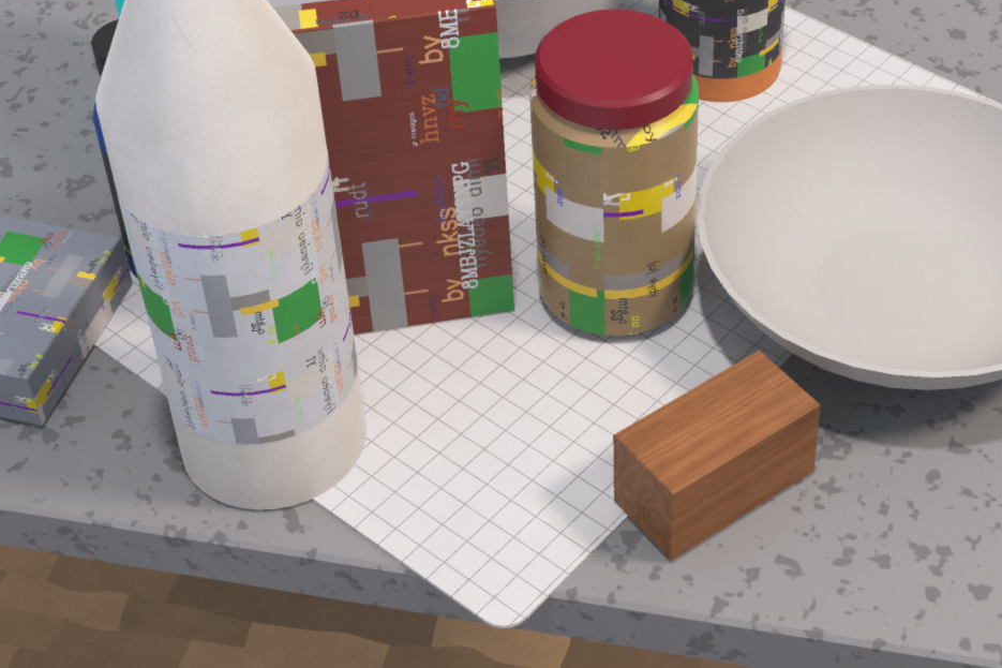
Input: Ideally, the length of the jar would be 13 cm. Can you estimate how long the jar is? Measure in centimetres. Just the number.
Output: 14
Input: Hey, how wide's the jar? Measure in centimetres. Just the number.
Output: 7
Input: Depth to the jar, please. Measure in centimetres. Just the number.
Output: 76
